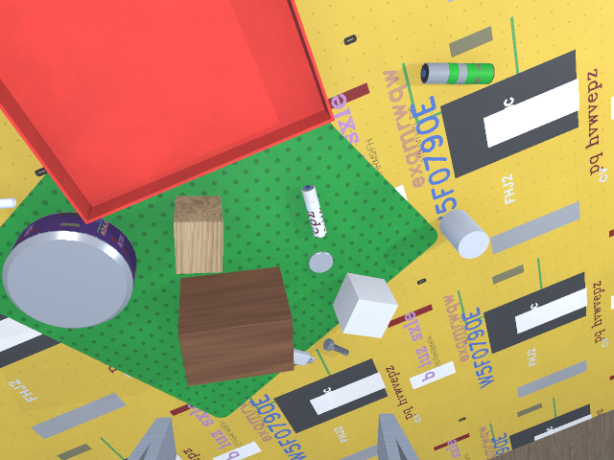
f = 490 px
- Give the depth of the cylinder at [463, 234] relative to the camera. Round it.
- 0.39 m, roughly.
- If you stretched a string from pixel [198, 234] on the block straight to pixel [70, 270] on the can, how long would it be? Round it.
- It's about 0.09 m.
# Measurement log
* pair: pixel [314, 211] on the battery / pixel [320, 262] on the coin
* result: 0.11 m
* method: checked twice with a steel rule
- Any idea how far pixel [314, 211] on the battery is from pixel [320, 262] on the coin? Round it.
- The answer is 0.11 m.
